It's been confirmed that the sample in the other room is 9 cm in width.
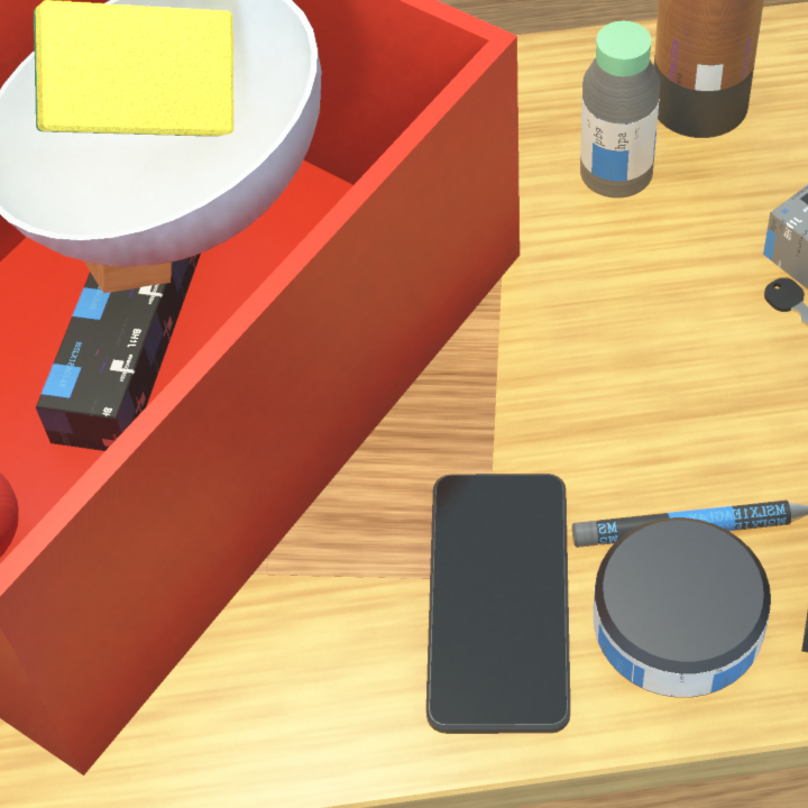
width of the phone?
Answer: roughly 6.9 cm
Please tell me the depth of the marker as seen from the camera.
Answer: roughly 86.9 cm
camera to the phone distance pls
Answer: roughly 84.8 cm
